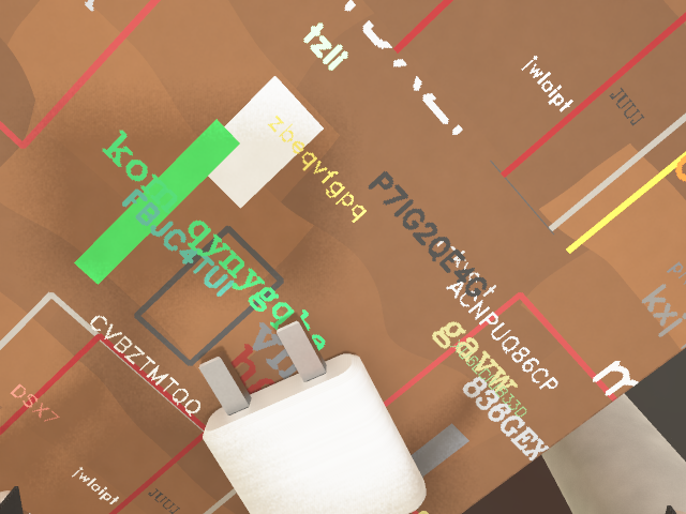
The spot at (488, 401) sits 0.16 meters from the camera.
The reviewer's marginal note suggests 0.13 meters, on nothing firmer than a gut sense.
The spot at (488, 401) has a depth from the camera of 0.16 meters.
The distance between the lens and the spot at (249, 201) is 0.15 meters.
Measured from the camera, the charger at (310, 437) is 0.15 meters away.
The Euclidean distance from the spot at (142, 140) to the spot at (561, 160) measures 0.1 meters.
